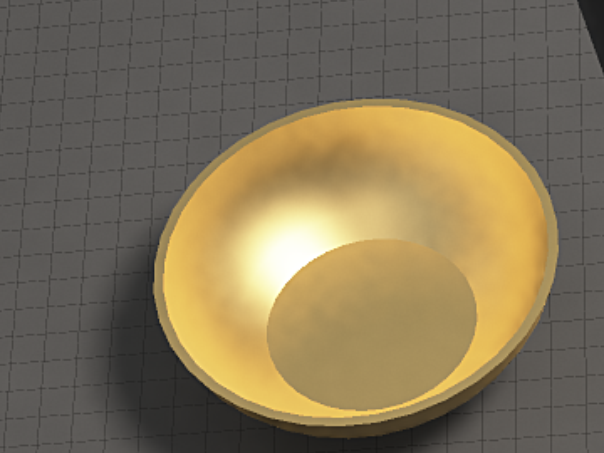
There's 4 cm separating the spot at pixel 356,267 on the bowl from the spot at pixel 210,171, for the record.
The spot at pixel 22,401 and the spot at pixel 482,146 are 12 cm apart.
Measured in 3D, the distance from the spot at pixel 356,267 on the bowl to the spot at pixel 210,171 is 4 cm.
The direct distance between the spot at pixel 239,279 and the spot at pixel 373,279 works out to 3 cm.
